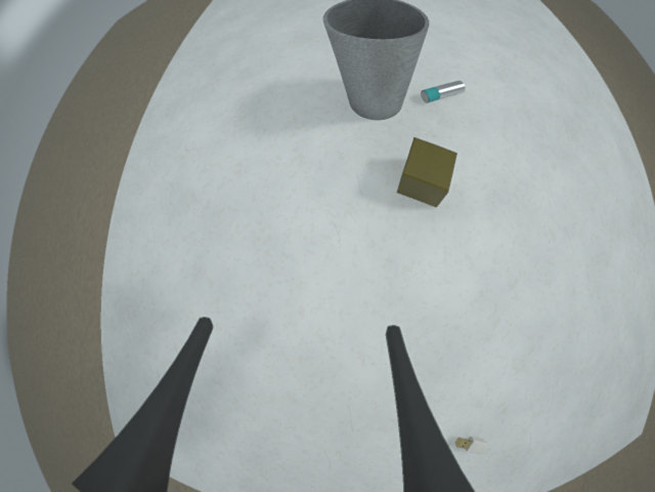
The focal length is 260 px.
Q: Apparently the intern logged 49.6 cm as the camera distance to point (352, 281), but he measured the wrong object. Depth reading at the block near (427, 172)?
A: 16.5 cm
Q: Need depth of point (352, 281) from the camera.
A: 19.4 cm
